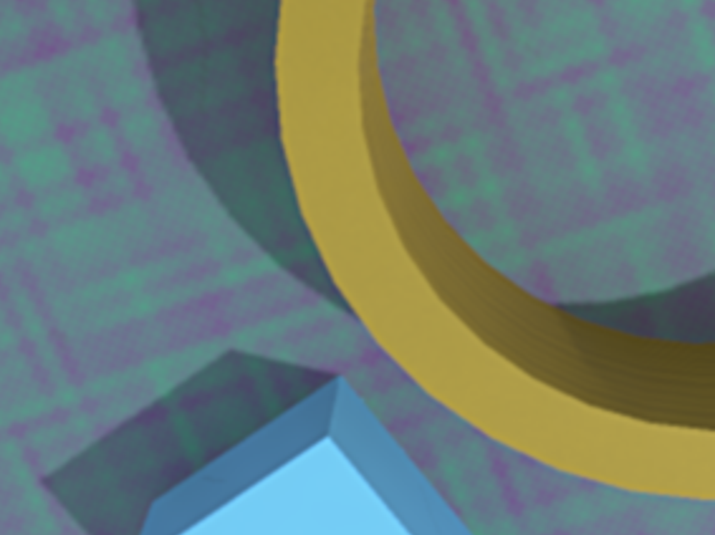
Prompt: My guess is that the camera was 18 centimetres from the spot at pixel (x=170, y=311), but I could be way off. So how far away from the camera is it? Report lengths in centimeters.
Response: 23.8 centimetres

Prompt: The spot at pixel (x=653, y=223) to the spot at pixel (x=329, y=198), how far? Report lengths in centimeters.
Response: 4.3 centimetres

